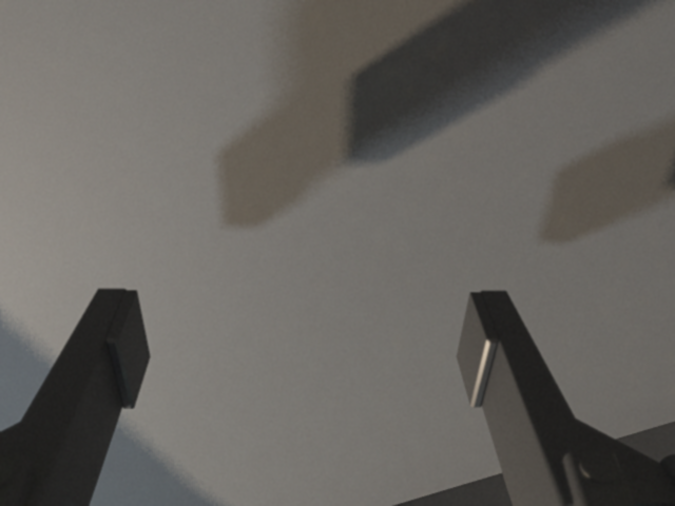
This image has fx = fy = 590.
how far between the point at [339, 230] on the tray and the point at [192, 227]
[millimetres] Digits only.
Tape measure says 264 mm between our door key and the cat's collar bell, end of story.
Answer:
33
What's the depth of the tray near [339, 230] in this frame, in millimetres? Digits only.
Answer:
132
